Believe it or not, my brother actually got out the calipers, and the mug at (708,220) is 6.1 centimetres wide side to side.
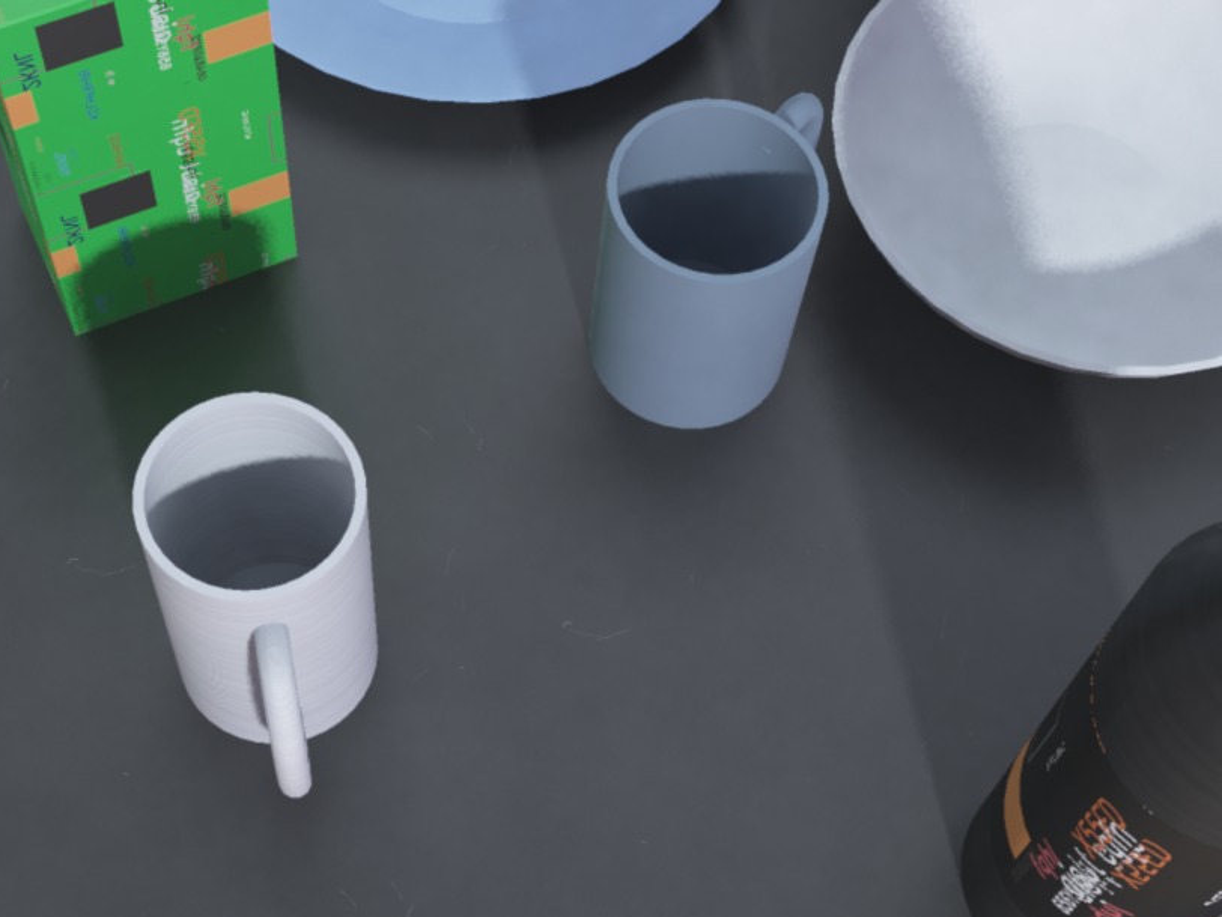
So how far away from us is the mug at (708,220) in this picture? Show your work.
Actual size = 6.1 cm (your figure)
Opposite edges: (599, 243), (810, 268)
Size in the image = sqrt((810 - 599)^2 + (268 - 243)^2) = 212 px
Focal length ≈ 2110 px
Depth = focal length * actual size / size in the image = 2110 * 6.1 / 212 = 60.7 cm
